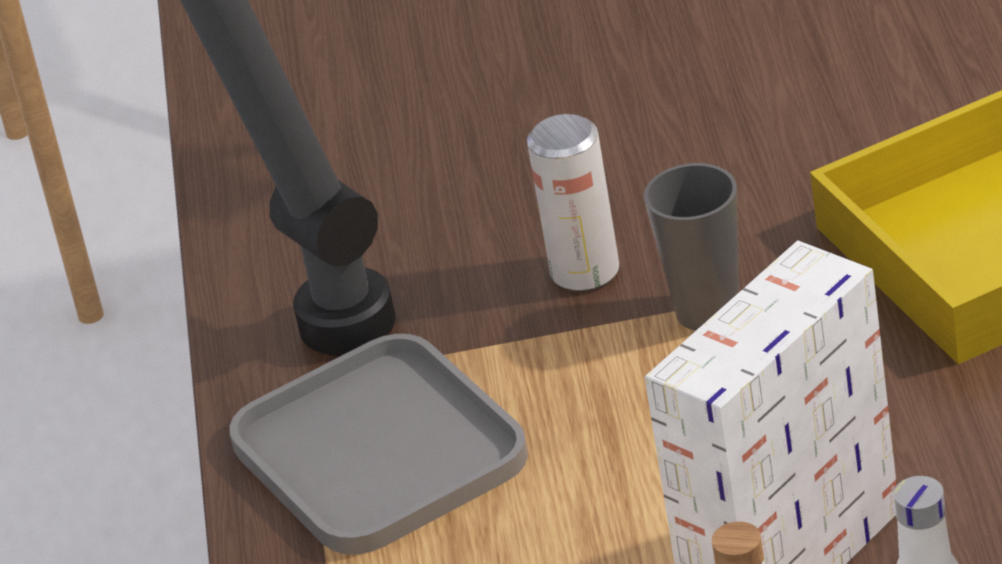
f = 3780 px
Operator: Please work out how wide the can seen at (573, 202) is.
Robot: Approx. 5 cm
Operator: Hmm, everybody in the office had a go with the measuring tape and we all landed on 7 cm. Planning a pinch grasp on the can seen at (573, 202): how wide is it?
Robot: 7 cm
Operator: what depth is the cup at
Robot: Approx. 370 cm
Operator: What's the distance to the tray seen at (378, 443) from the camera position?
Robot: Approx. 372 cm
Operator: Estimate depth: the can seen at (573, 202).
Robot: Approx. 379 cm
